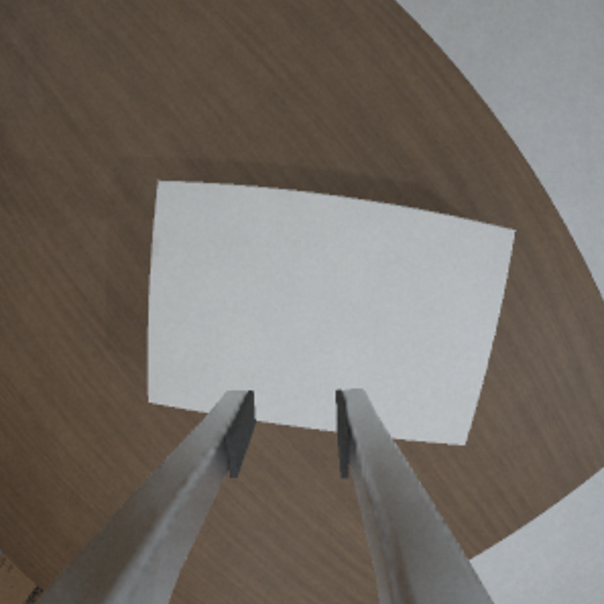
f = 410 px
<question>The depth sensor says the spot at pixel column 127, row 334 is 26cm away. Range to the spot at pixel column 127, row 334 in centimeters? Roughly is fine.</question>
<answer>26cm, going by the figure you gave.</answer>
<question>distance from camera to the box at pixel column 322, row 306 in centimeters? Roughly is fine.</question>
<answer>It's 20cm away.</answer>
